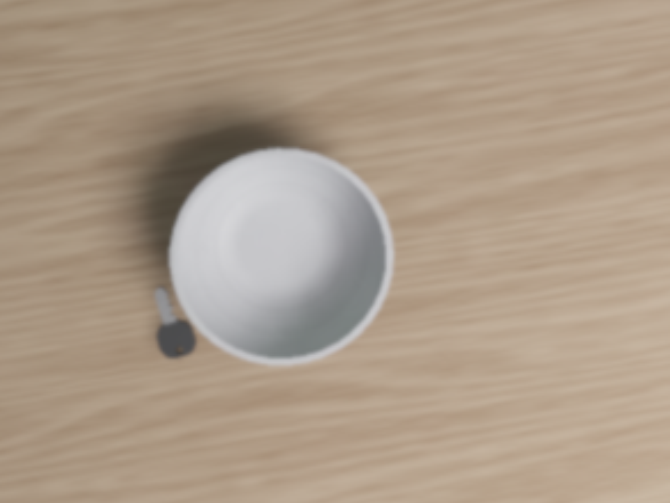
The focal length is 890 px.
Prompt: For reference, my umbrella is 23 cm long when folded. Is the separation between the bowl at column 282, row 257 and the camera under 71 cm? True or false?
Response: True

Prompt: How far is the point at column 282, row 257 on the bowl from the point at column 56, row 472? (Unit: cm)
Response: 17

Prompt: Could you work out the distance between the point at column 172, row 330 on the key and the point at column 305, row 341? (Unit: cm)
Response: 7

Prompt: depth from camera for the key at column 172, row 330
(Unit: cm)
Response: 46

